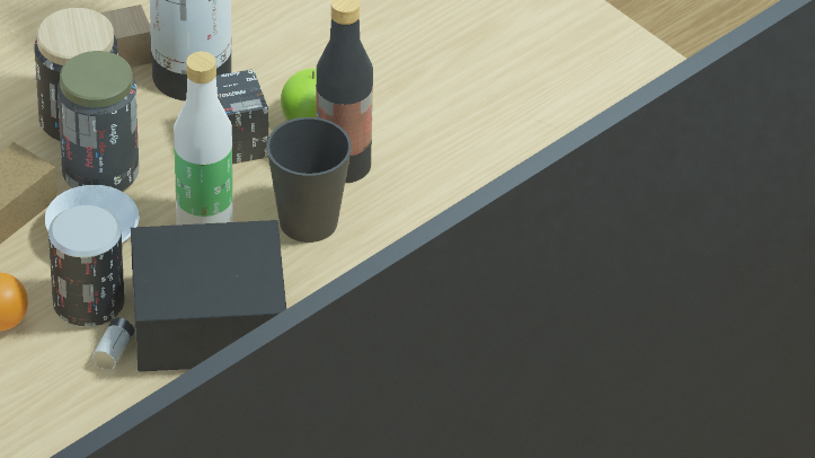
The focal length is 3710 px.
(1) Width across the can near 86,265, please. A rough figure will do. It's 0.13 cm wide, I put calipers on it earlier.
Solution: It looks closer to 7 cm, so I'd double-check that 0.13 cm.
